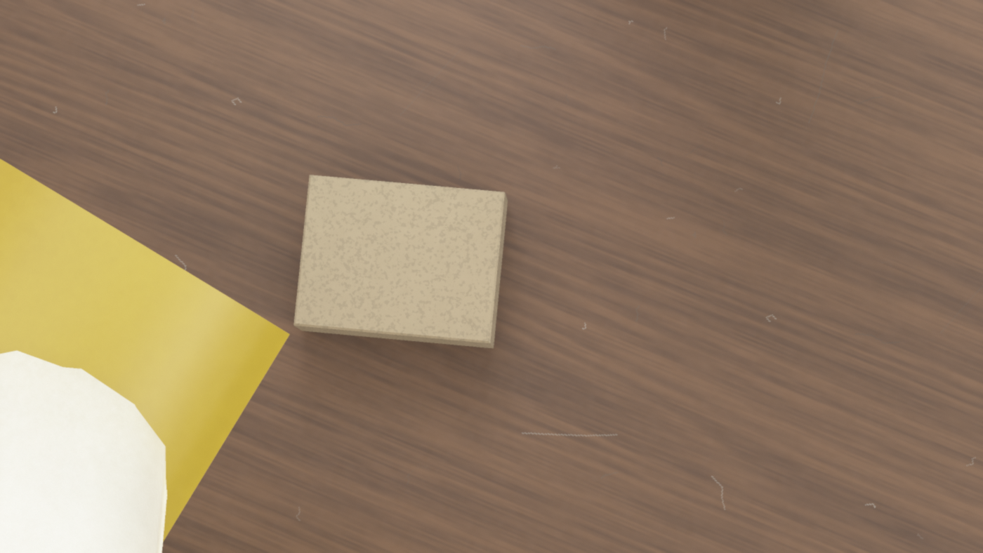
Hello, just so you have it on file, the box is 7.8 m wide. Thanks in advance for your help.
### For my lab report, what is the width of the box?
It looks closer to 7.8 centimeters, so I'd double-check that 7.8 m.

